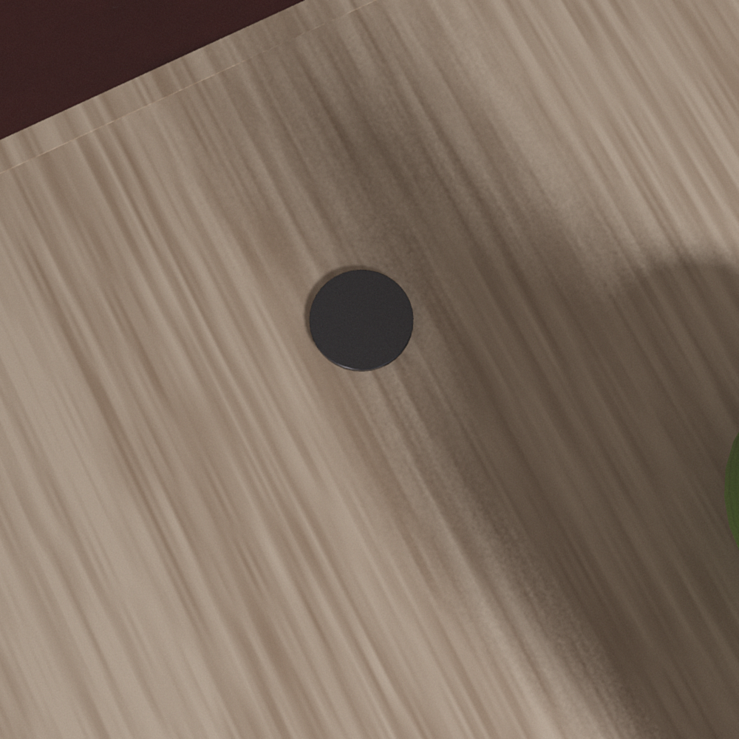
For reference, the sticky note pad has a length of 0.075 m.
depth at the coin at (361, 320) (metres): 0.374
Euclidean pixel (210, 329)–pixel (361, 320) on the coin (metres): 0.037
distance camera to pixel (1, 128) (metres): 1.069
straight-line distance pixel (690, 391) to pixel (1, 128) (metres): 0.791
